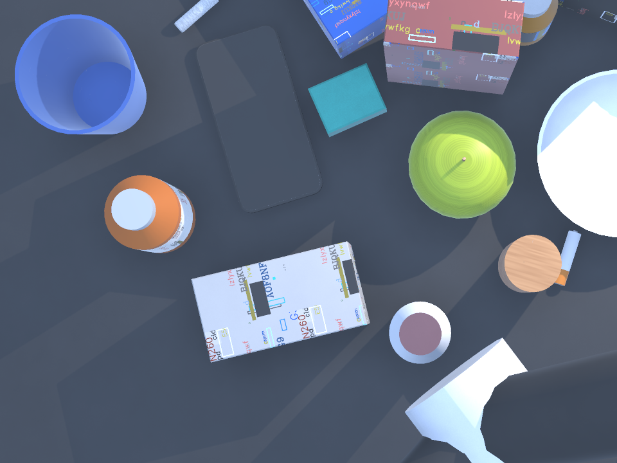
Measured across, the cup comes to 9.2 cm.
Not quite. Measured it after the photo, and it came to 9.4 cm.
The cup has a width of 9.4 cm.
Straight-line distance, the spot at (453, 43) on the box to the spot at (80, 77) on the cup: 35 cm.
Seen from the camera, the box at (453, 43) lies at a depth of 99.9 cm.
